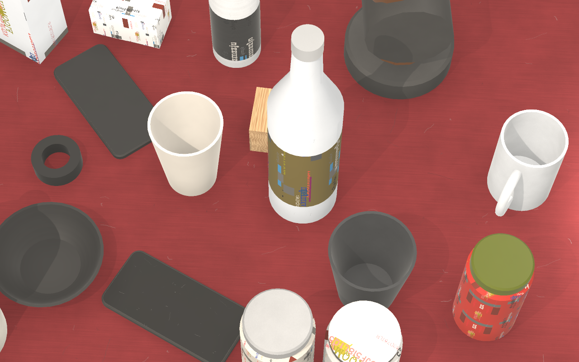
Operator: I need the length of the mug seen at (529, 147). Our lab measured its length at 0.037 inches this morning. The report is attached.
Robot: Roughly 4.6 inches. The 0.037 inches figure must have the wrong number or unit.
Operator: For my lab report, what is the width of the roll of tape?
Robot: 2.1 inches
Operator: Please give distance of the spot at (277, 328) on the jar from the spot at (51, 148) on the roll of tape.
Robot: 15.5 inches
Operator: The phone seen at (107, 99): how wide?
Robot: 2.8 inches
